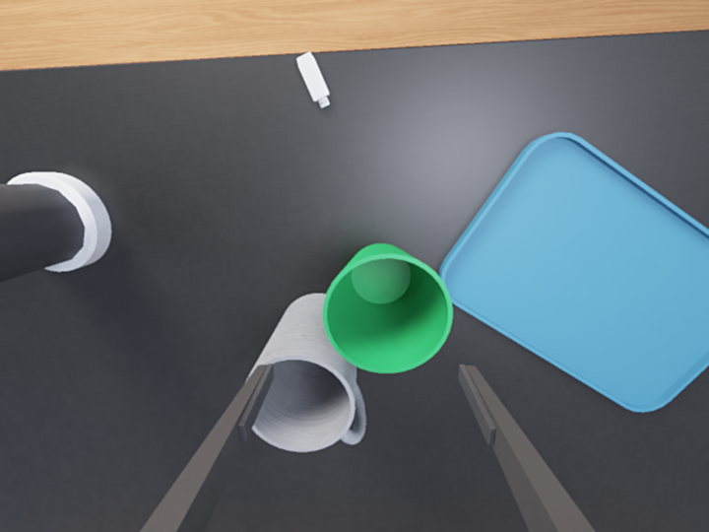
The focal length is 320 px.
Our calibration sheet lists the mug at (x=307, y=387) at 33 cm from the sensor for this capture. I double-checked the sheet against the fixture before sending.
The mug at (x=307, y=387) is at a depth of 33 cm.
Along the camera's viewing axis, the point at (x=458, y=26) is 97.7 cm out.
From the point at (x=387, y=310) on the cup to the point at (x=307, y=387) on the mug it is 11.3 cm.
